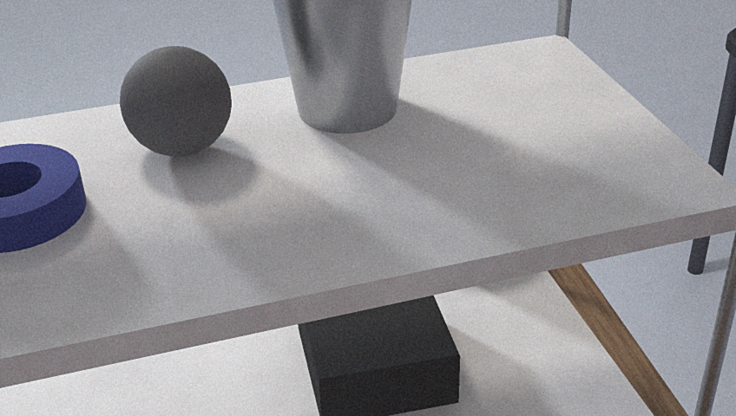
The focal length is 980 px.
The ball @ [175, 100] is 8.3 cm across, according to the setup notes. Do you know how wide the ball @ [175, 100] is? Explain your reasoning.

Real size ≈ 8.3 cm (your figure)
No estimate is needed, so the answer is 8.3 cm.
